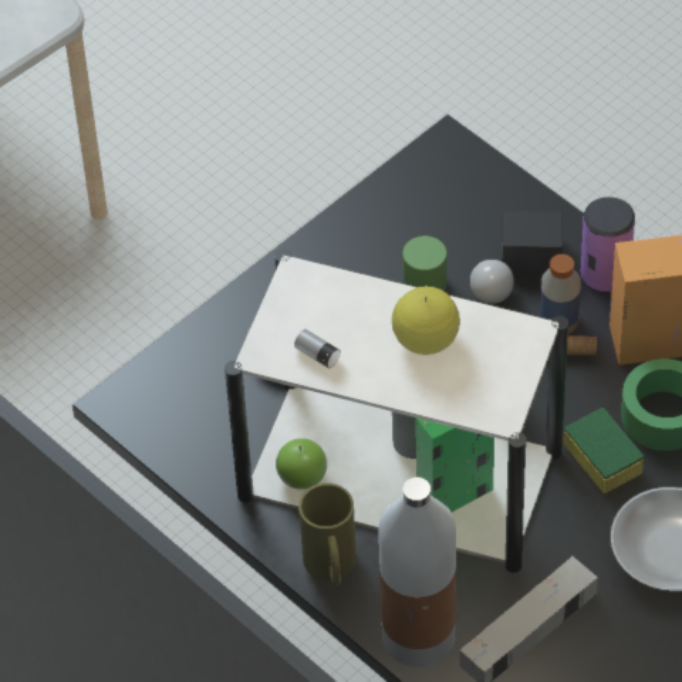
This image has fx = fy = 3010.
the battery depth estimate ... 3.5 m
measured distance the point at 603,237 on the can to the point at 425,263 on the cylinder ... 0.23 m
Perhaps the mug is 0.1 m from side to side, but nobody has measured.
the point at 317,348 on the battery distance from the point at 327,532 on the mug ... 0.23 m
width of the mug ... 0.06 m
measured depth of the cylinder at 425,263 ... 3.87 m
